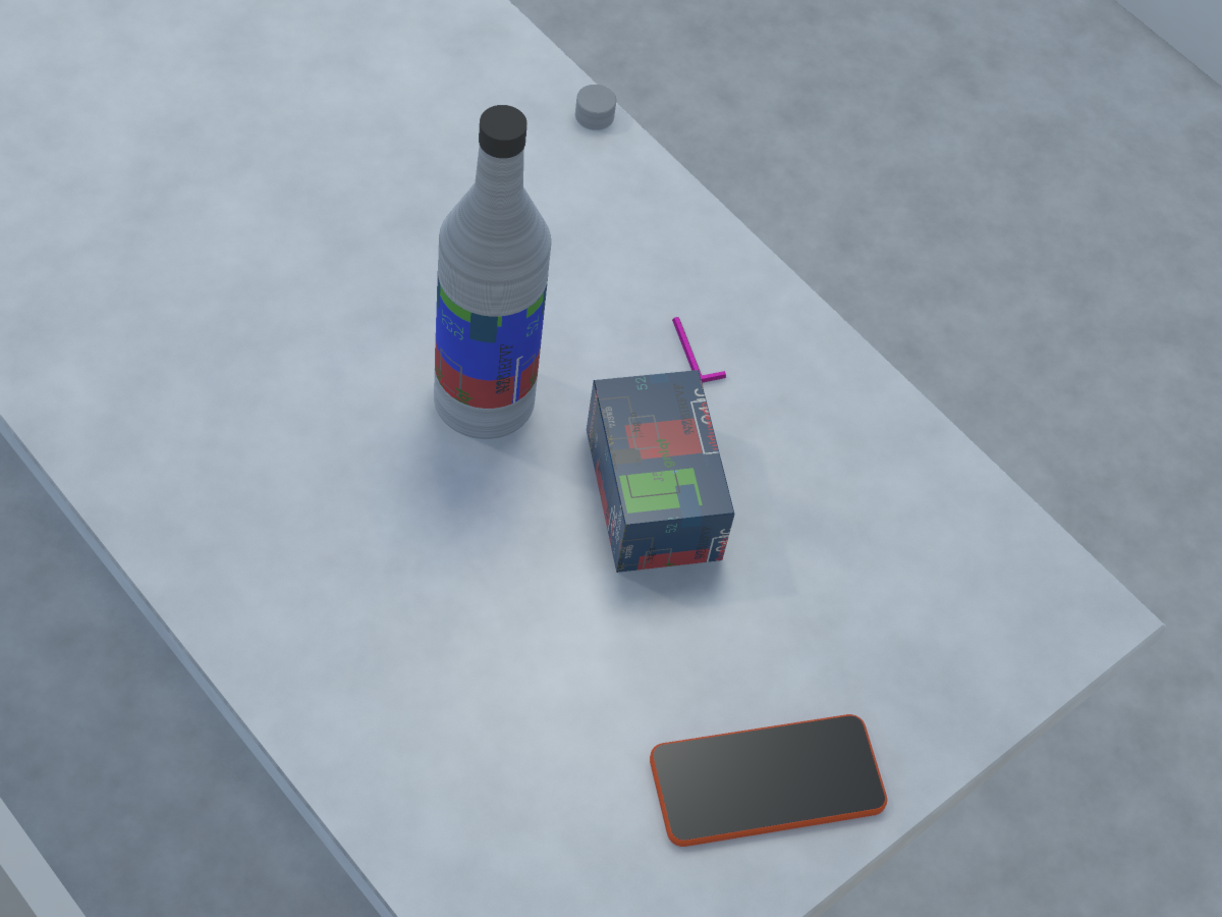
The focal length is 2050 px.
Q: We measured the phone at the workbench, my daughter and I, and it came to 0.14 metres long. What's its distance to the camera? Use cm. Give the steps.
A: Real span = 14.0 cm (your figure)
Edge pixels: (658, 797), (875, 762)
Span in the image = √((875 − 658)² + (797 − 762)²) = 220 px
Distance from the camera = focal length × real span / span in the image = 2050 × 14.0 / 220 = 130.5 cm
